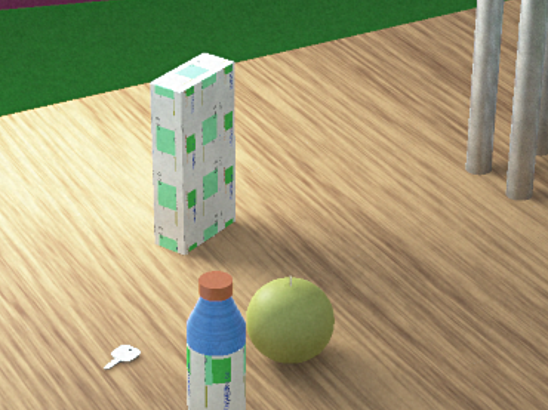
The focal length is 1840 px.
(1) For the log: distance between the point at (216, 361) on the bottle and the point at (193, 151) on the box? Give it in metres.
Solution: 0.34
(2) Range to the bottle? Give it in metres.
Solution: 1.61
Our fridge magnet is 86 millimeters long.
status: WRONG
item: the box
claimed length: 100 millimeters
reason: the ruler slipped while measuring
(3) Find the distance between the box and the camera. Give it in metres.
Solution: 1.89
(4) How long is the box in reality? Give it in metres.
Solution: 0.2
